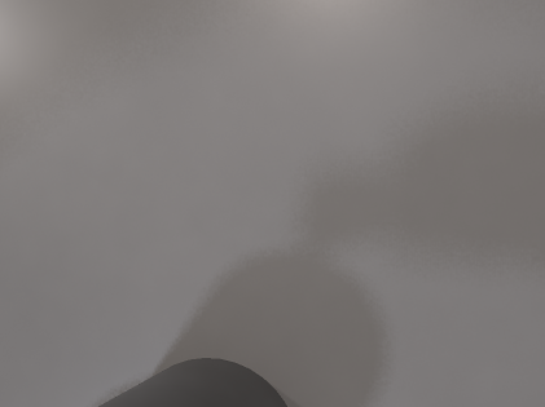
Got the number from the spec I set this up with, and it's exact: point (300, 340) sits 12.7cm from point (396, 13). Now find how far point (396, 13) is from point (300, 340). 12.7cm
